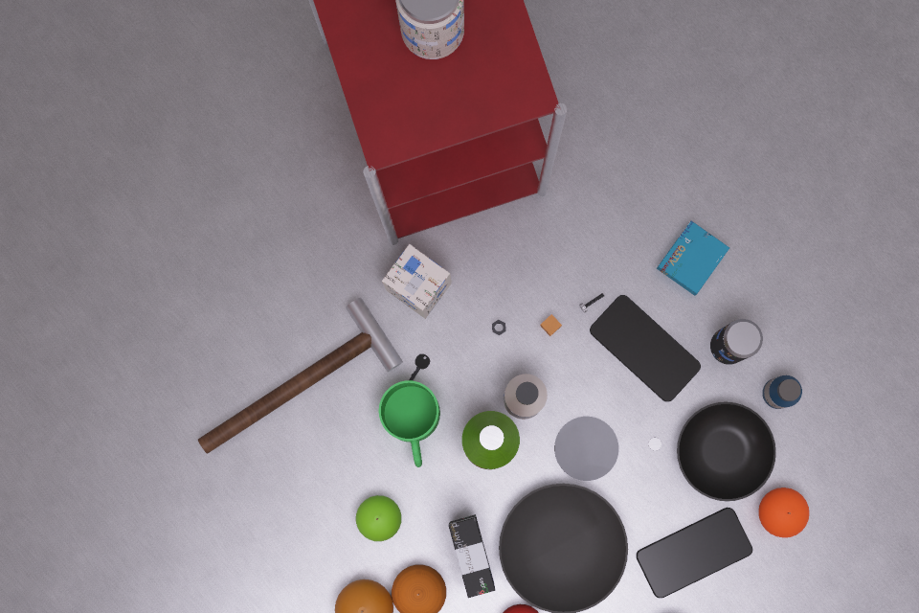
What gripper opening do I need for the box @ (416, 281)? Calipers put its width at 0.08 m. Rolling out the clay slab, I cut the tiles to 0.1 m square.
0.08 m.
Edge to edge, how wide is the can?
About 0.05 m.
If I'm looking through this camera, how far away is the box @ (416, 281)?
About 2.34 m.
